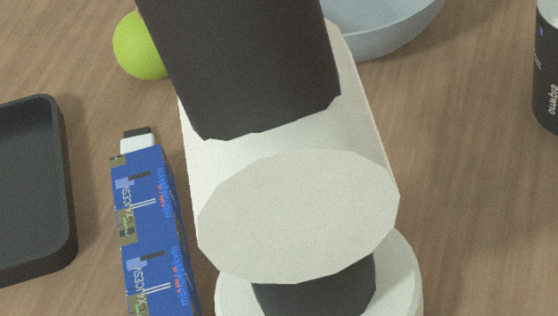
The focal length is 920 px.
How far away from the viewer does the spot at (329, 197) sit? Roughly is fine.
44 centimeters
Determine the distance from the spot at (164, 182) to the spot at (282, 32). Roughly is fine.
29 centimeters
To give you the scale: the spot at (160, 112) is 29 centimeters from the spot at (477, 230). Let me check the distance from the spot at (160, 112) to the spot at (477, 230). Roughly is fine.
29 centimeters
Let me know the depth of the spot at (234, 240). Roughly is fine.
46 centimeters
